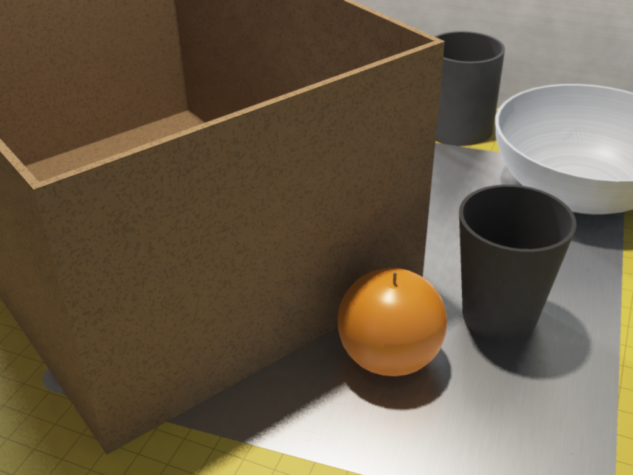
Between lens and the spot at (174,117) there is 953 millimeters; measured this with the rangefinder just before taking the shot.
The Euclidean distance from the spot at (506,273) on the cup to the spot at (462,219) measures 54 millimeters.
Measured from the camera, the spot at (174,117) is 953 millimeters away.
